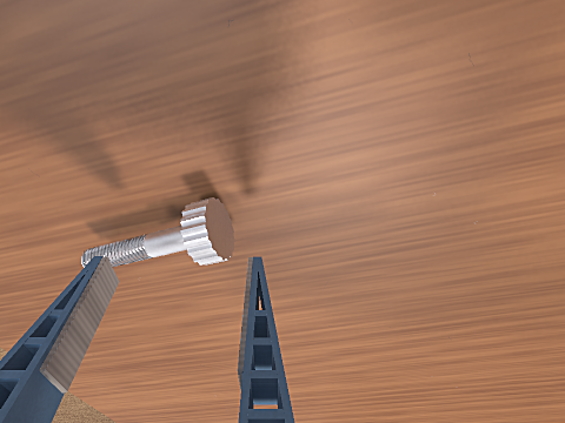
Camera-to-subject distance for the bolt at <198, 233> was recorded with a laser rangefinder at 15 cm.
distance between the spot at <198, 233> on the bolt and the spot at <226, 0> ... 9.5 cm
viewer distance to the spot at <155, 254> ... 16.8 cm
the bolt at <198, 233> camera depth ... 15 cm
